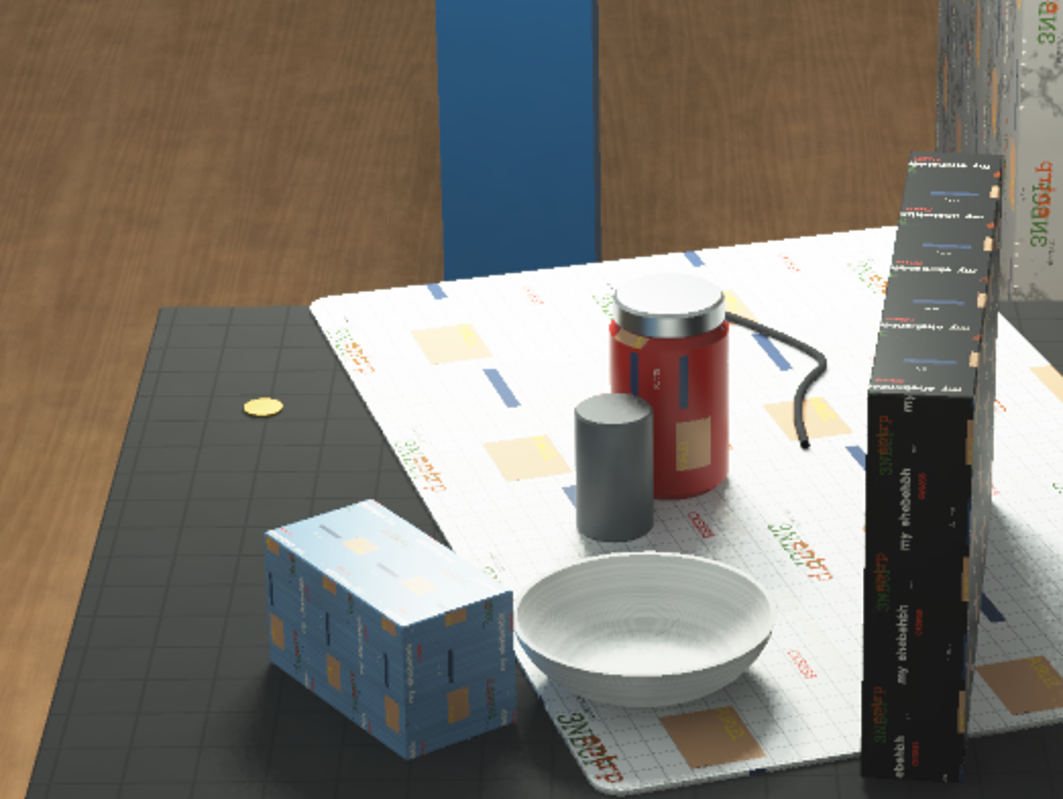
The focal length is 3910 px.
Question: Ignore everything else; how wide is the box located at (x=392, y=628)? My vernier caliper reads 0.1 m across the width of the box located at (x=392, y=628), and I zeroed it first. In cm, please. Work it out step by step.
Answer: True size = 10.0 cm, as given
There's nothing to calculate: the width is 10.0 cm.
